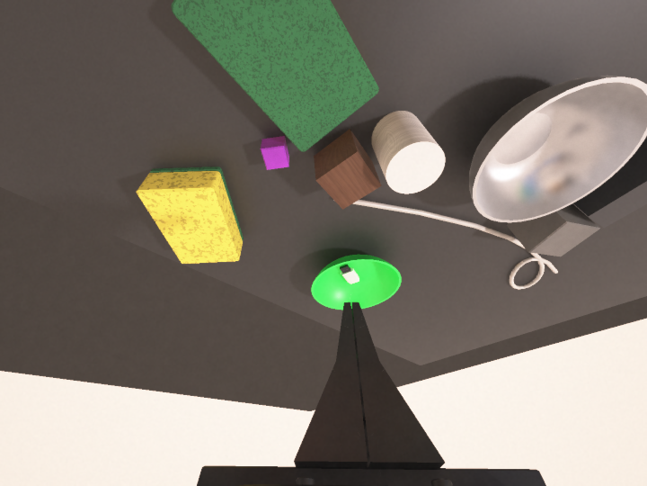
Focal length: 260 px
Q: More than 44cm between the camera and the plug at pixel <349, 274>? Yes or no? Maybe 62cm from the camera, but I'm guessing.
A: no
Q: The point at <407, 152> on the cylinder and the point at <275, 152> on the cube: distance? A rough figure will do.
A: 10cm
